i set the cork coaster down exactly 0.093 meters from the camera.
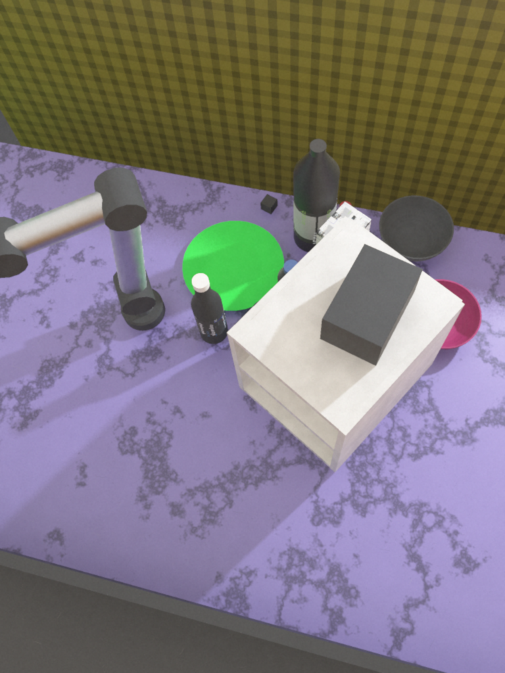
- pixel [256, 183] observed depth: 2.039 meters
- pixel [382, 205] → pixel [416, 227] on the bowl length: 0.508 meters
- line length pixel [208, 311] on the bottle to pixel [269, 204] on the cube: 0.359 meters
